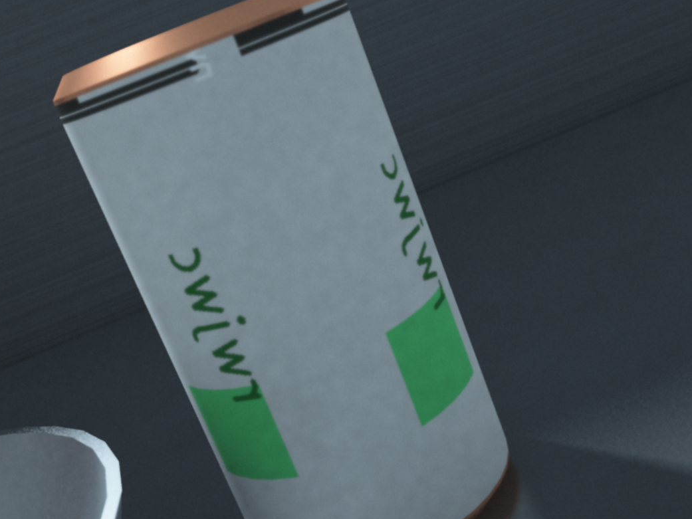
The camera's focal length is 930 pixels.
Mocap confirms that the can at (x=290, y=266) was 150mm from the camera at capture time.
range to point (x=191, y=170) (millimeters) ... 146
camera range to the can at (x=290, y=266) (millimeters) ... 150
